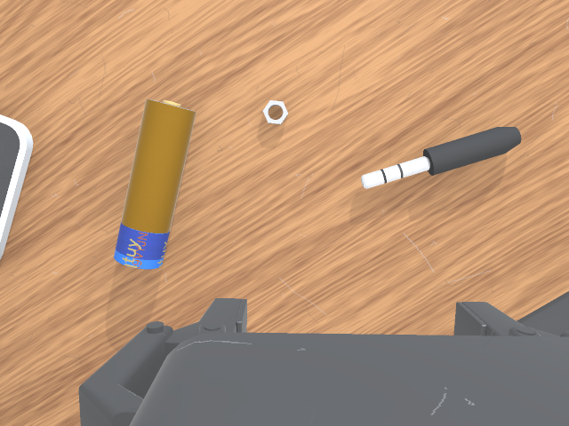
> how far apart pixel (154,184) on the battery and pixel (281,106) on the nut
It's about 2.5in.
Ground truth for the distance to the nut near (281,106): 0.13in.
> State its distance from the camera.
About 7.6in, going by the photo. Is 0.13in a typo?
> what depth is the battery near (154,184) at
Estimated at 7.2in.
